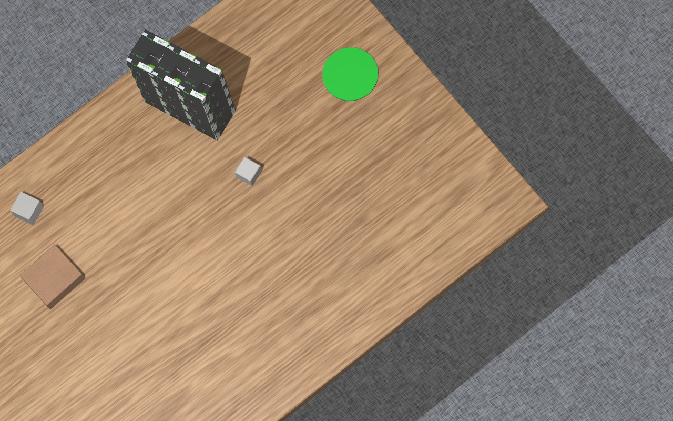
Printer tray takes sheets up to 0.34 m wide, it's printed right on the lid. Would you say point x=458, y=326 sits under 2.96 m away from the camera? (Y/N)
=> N
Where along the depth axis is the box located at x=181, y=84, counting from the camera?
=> 3.68 m
